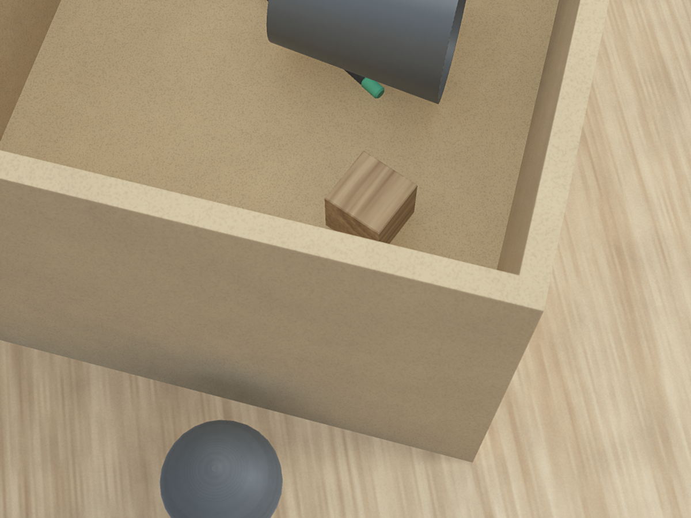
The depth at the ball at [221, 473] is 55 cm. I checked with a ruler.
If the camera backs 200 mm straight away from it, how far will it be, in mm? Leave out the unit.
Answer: 750
